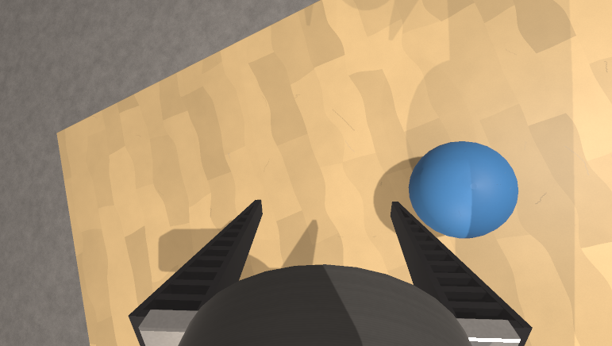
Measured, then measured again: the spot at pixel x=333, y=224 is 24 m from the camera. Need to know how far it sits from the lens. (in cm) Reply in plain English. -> Roughly 24.5 centimetres. The 24 m figure must have the wrong number or unit.
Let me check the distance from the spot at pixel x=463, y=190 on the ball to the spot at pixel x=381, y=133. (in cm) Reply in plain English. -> It comes to 9.7 centimetres.
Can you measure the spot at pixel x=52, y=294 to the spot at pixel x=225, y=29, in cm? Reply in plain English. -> Looks like 173.1 centimetres.
